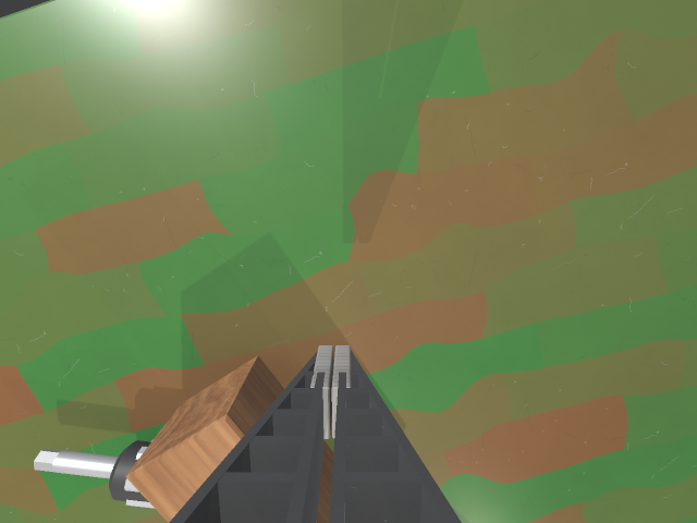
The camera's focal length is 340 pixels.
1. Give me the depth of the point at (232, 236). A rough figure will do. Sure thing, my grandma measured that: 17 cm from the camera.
17 cm
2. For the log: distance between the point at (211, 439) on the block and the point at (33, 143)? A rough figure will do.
16 cm
